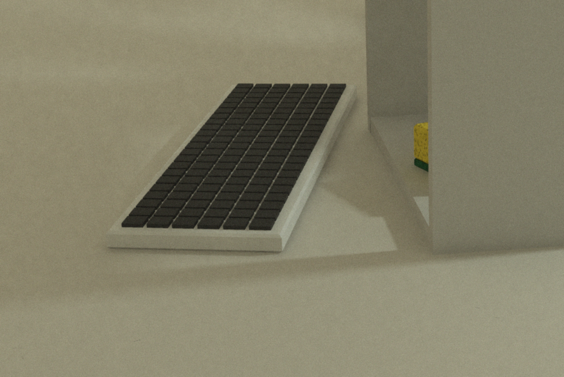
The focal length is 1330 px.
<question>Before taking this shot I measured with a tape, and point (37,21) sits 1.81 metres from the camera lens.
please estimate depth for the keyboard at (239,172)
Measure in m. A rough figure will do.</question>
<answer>1.08</answer>
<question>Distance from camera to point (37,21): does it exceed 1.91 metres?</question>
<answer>no</answer>
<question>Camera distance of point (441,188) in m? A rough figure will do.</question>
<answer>0.92</answer>
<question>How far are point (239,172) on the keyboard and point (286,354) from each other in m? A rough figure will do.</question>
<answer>0.31</answer>
